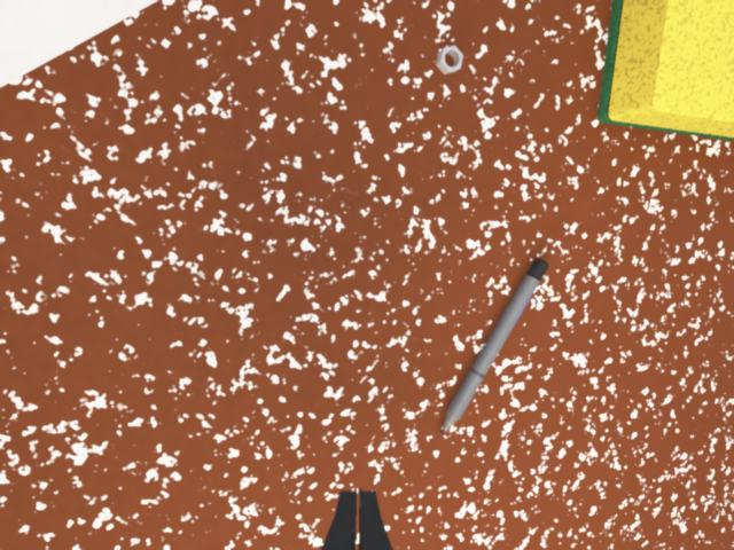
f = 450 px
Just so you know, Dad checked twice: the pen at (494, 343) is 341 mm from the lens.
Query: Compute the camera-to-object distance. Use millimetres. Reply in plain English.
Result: In camera coordinates, the pen at (494, 343) has a depth of 341 mm.
